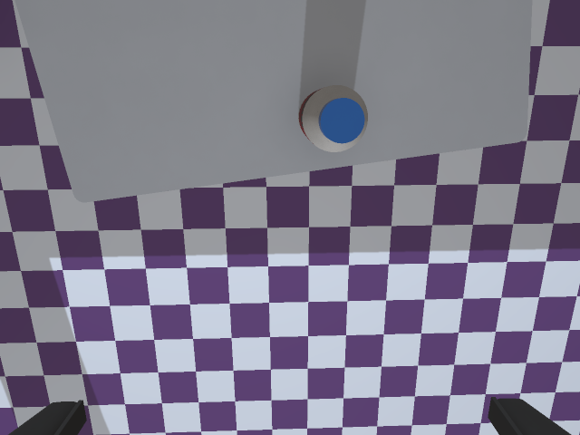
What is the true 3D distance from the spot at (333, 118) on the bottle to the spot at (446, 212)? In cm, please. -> 19.7 centimetres
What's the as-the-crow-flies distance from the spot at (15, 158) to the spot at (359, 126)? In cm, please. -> 32.4 centimetres
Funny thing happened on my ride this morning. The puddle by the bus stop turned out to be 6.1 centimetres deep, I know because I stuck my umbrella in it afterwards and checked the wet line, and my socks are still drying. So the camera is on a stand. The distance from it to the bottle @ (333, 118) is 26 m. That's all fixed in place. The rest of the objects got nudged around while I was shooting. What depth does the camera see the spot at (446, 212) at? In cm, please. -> 39.2 centimetres
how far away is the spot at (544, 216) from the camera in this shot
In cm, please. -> 39.6 centimetres
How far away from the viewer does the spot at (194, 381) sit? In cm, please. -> 43.9 centimetres
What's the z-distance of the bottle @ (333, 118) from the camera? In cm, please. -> That 26 m doesn't fit this picture. I'd estimate 25.8 centimetres.
